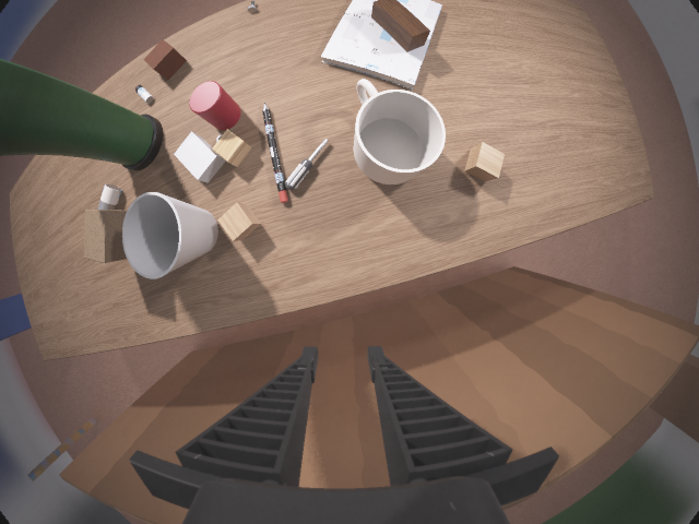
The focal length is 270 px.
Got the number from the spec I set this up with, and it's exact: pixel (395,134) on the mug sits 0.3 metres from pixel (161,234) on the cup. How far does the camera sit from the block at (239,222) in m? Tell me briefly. The camera is 0.27 m from the block at (239,222).
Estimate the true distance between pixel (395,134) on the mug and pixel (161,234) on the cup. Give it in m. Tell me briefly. Straight line: 0.3 m.
